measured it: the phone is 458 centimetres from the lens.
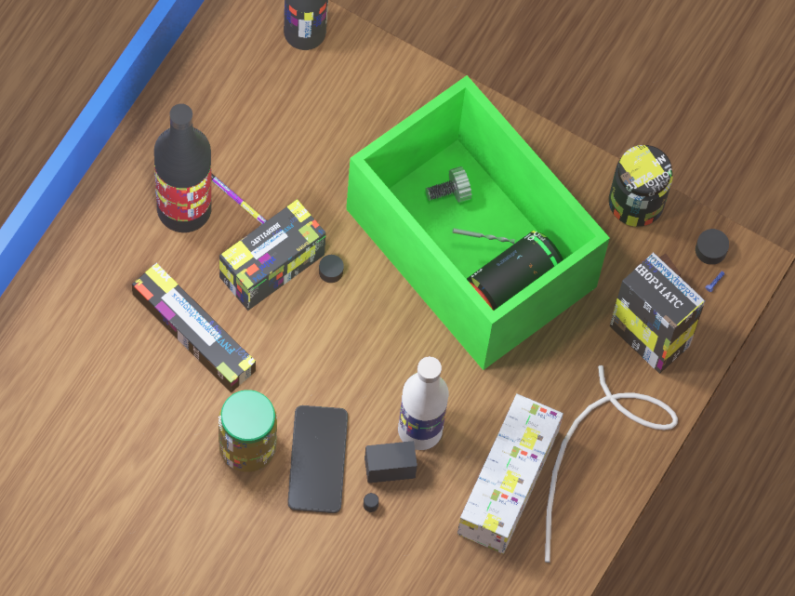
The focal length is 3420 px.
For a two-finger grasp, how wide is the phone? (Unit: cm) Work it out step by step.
Distance ≈ 458.0 cm, as given
Endpoints: (291, 457), (344, 461)
Span in pixels = √((344 - 291)² + (461 - 457)²) = 53 px
True span = distance × span in pixels / focal length = 458.0 × 53 / 3420 = 7.1 cm
